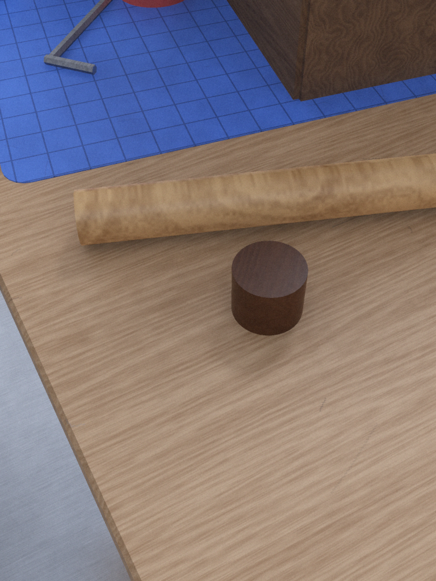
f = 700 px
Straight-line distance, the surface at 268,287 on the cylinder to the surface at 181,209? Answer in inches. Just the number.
2.3
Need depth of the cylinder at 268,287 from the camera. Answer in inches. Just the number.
10.6
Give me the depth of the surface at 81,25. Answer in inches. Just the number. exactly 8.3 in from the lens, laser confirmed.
8.3
